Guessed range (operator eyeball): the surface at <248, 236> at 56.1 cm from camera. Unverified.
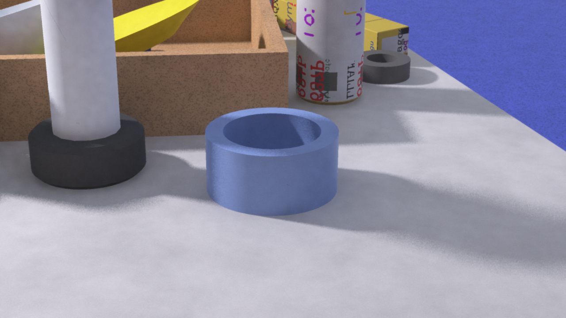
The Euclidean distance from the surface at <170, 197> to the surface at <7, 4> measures 45.7 cm.
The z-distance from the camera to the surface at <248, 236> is 68.8 cm.
